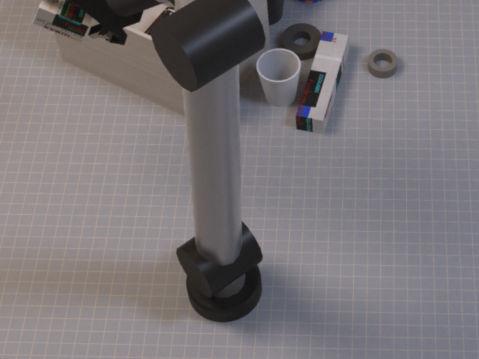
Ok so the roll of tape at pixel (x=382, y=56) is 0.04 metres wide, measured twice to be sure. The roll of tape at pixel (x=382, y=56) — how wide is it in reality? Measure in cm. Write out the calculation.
Physical size = 4.0 cm, as given
No estimate is needed, so the answer is 4.0 cm.
